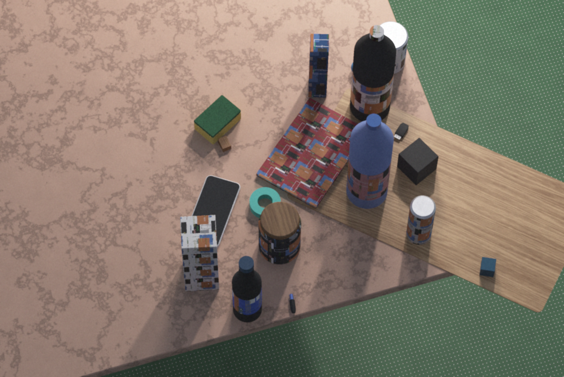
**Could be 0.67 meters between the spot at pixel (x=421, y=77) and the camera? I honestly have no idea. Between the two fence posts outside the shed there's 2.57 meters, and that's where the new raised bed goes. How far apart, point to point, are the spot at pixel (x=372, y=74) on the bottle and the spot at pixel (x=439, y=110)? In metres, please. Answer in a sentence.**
The spot at pixel (x=372, y=74) on the bottle and the spot at pixel (x=439, y=110) are 1.26 meters apart.

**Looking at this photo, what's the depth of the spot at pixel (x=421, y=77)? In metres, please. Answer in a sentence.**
The distance from the camera to the spot at pixel (x=421, y=77) is 5.35 meters.

